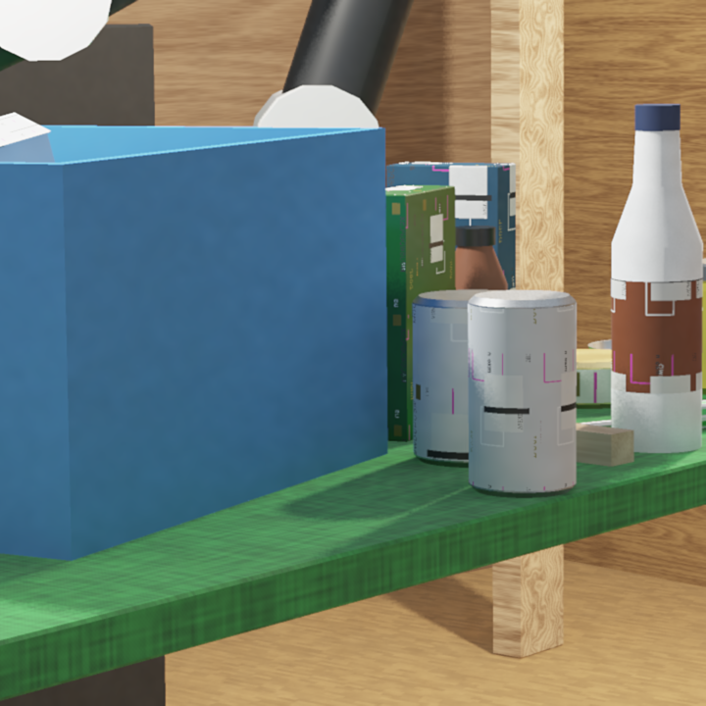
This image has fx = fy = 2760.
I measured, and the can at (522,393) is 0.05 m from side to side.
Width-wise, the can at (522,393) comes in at 0.05 m.
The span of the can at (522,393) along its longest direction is 0.1 m.
